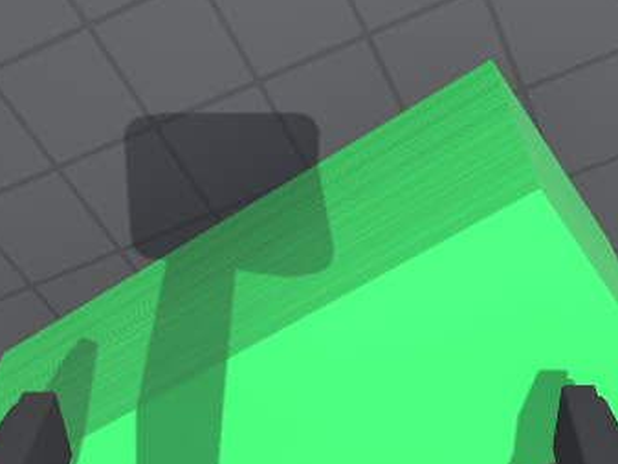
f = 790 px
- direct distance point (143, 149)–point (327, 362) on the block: 7 centimetres
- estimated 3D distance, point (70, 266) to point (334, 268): 9 centimetres
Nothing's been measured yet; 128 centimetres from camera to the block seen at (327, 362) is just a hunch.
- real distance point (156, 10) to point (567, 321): 10 centimetres
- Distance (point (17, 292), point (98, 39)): 8 centimetres
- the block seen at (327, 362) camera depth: 15 centimetres
